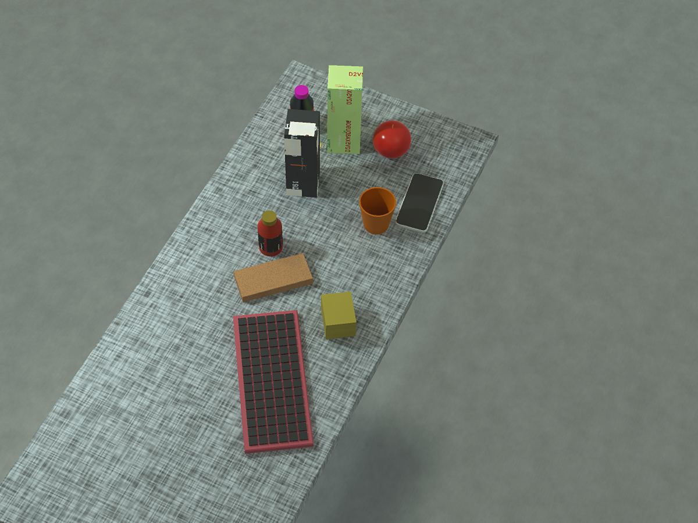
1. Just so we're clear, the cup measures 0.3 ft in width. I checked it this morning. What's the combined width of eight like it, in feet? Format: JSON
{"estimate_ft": 2.4}
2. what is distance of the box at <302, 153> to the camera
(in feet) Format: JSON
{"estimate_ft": 11.3}
